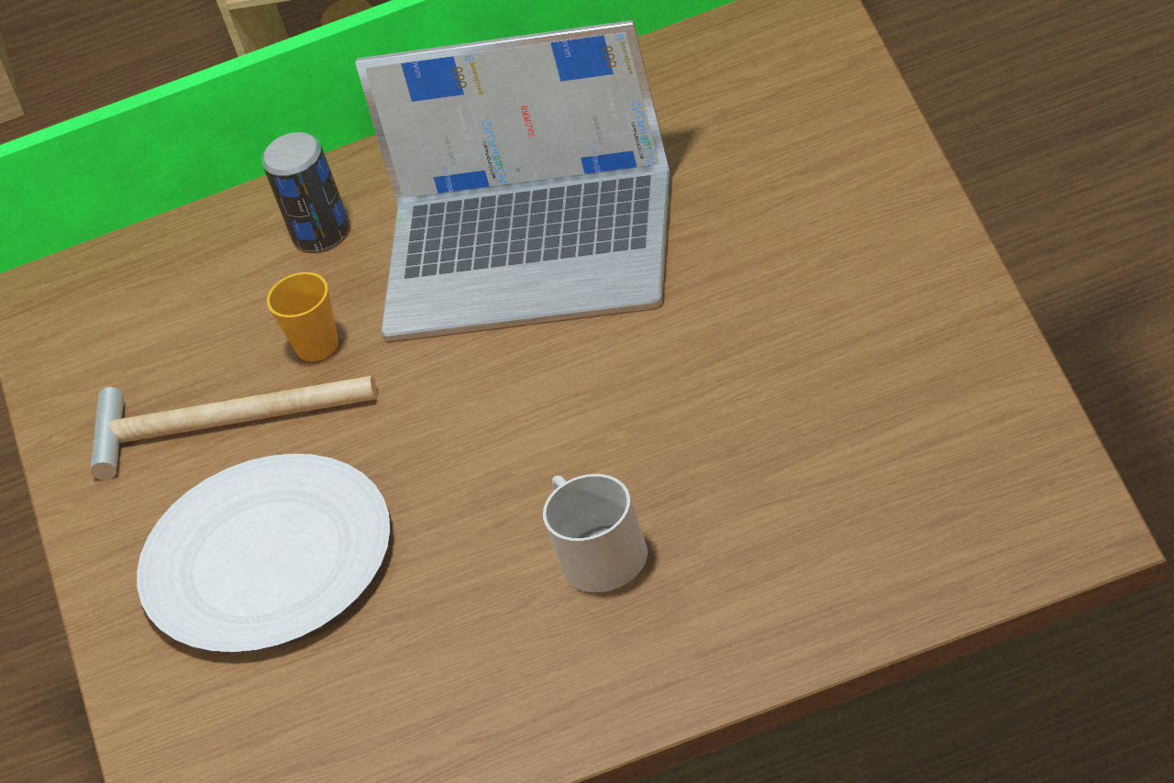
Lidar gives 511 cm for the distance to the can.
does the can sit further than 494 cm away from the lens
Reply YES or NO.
YES.
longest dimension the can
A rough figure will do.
15 cm.
